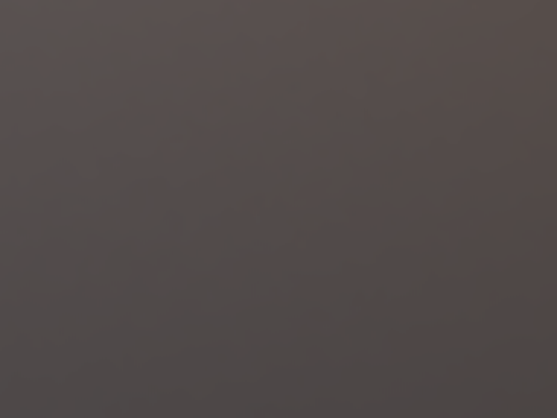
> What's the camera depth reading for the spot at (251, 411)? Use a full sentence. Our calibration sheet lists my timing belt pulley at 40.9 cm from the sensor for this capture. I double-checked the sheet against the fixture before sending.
The distance between the lens and the spot at (251, 411) is 27.8 cm.
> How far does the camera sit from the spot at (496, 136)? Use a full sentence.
The range from the camera to the spot at (496, 136) is 26 cm.
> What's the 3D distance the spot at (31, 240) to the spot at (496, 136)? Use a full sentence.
The spot at (31, 240) and the spot at (496, 136) are 9.3 cm apart.
